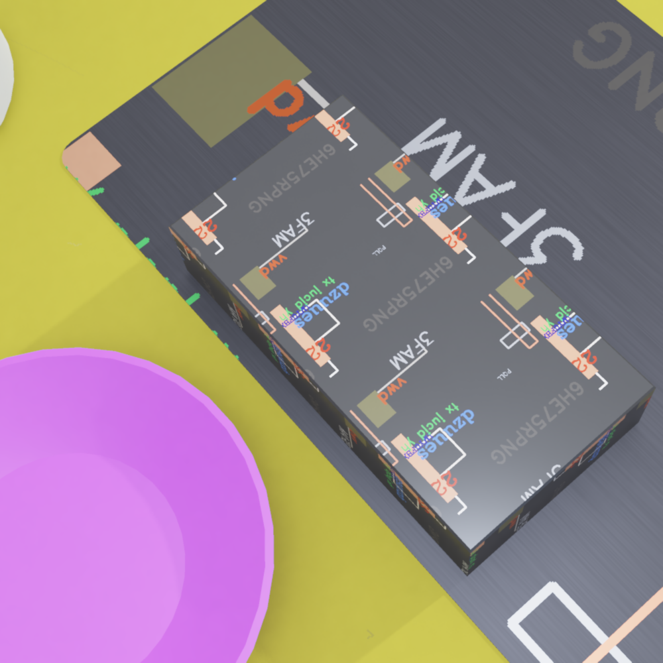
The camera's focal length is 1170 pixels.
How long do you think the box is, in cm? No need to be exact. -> 17 centimeters
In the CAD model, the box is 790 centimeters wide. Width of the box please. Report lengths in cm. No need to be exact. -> Roughly 9 centimeters. The 790 centimeters figure must have the wrong number or unit.
